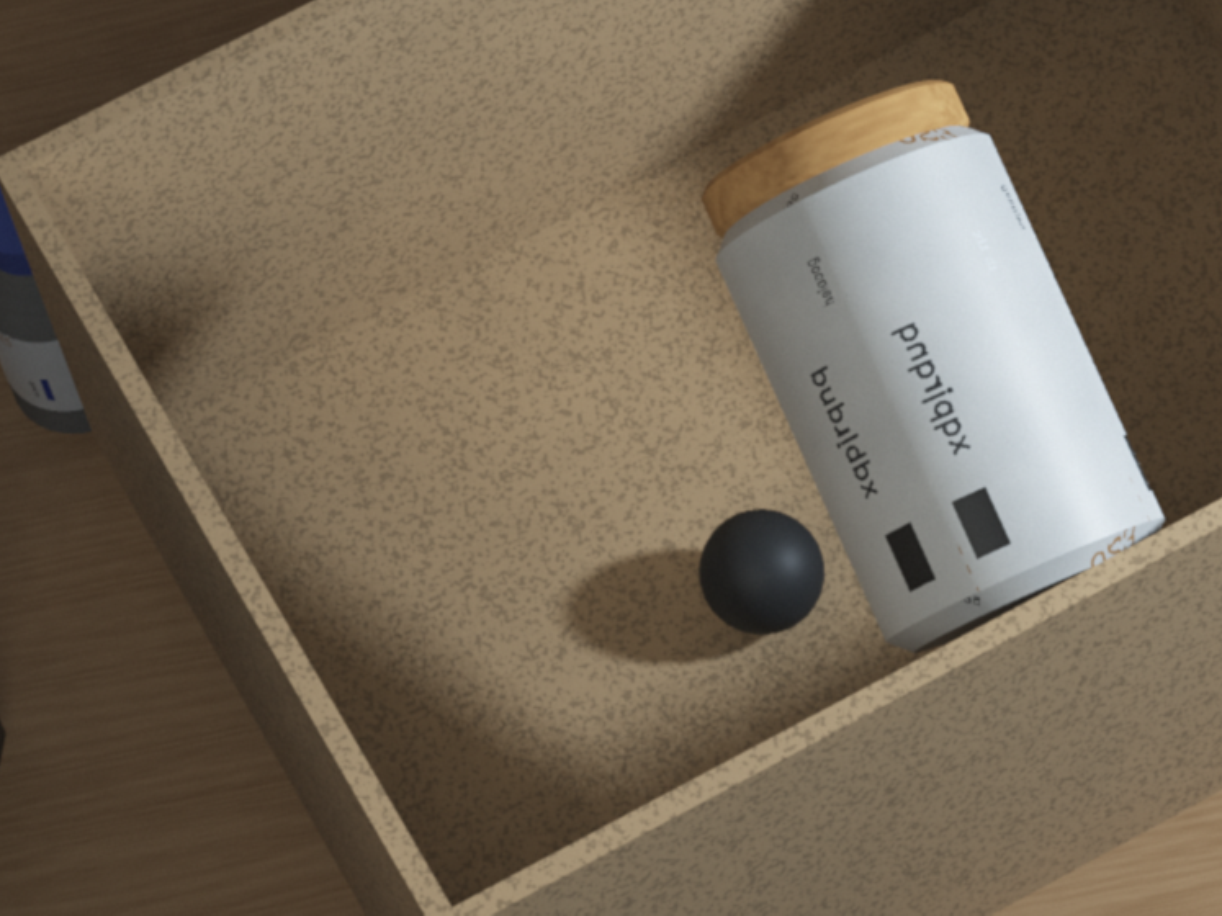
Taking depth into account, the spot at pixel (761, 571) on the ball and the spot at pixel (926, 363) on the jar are 0.6ft apart.
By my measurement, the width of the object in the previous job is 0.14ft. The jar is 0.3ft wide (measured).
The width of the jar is 0.3ft.
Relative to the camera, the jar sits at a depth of 5ft.
